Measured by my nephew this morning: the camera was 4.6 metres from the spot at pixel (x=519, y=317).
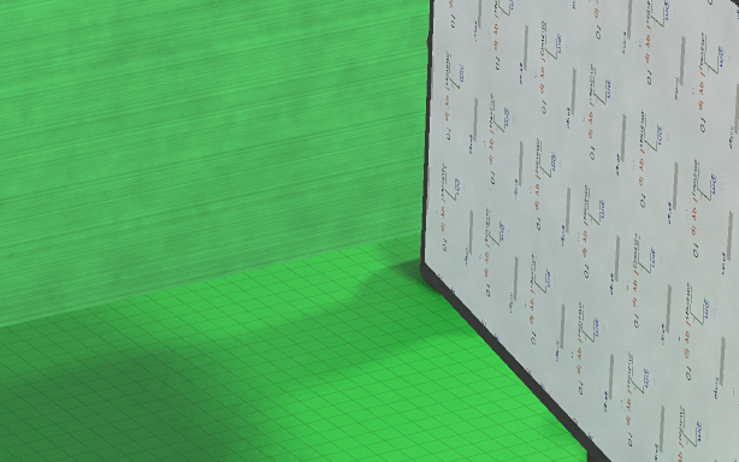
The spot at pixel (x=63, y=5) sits 8.05 metres from the camera.
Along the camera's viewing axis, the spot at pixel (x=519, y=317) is 4.6 metres out.
